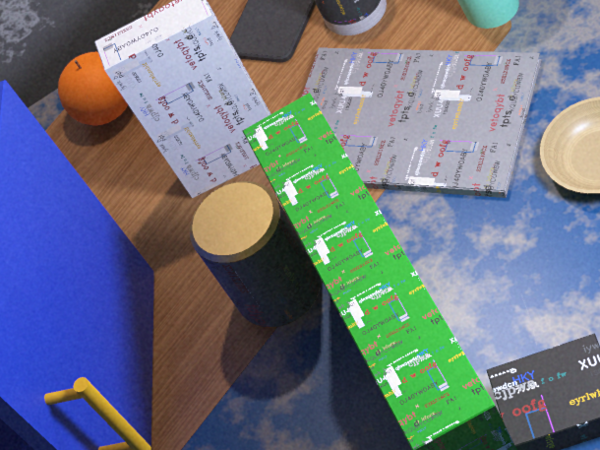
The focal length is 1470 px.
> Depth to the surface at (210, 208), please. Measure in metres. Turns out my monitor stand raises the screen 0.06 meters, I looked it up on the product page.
1.139 m
